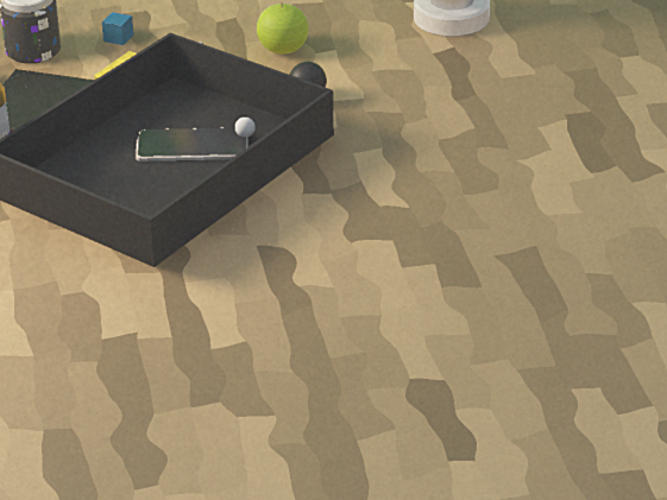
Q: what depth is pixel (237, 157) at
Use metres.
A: 2.72
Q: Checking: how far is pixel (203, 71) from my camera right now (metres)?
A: 2.99
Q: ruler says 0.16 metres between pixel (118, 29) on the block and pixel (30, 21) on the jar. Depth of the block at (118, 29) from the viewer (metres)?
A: 3.41
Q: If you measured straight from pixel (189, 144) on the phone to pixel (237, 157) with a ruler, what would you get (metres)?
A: 0.19
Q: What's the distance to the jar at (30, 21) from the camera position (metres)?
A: 3.32
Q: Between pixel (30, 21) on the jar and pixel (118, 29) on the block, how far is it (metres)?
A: 0.16
